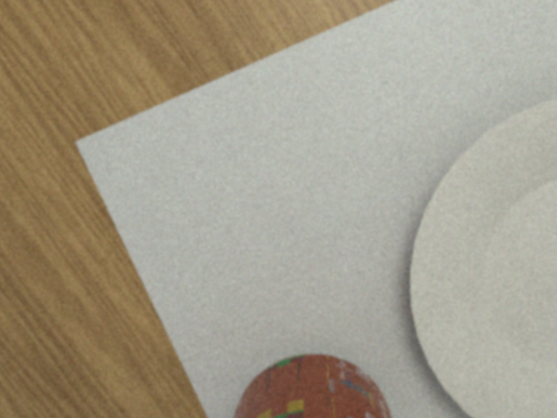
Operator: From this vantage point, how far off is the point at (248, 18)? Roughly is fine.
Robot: 10 inches
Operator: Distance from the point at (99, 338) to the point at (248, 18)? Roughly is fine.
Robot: 6 inches
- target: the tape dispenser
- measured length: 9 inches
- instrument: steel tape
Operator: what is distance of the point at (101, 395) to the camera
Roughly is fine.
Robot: 11 inches
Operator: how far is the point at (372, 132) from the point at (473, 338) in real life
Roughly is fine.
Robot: 4 inches
